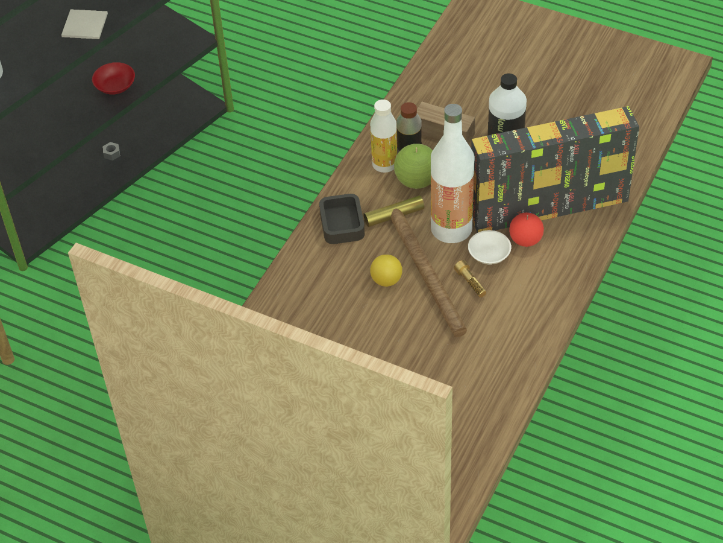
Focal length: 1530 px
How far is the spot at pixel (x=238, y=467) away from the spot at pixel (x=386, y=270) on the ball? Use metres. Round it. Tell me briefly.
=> Roughly 0.5 m.
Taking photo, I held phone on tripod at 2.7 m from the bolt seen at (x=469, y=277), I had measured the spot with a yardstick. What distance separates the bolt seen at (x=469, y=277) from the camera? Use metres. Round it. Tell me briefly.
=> 2.7 m from the camera.
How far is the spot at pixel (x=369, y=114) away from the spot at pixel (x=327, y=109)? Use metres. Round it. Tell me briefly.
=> Straight line: 0.1 m.
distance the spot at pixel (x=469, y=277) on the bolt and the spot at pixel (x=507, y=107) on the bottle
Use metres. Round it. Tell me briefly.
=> Straight line: 0.3 m.
